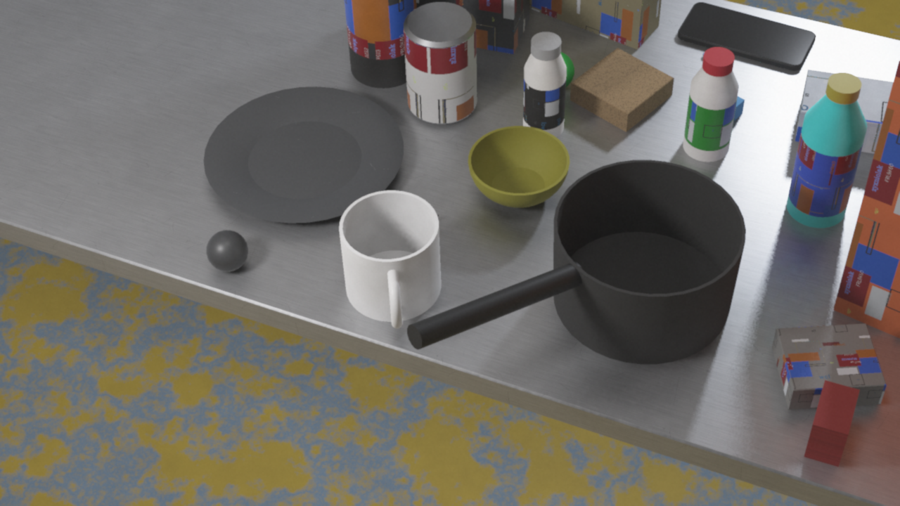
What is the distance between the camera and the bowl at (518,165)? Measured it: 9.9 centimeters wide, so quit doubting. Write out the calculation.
True size = 9.9 cm (given)
Endpoints: (469, 166), (568, 166)
Apparent size = 568 - 469 = 99 px
Focal length: about 1430 px
Depth = focal length * true size / apparent size = 1430 * 9.9 / 99 = 143.0 cm
